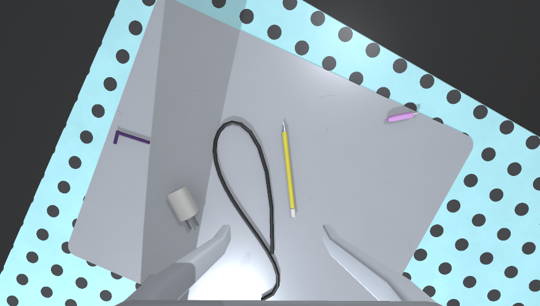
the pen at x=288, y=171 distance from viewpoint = 324 mm.
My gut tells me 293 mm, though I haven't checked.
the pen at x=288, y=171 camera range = 324 mm.
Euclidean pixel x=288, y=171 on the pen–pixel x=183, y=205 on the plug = 163 mm.
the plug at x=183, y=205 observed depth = 311 mm.
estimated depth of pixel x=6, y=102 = 1291 mm.
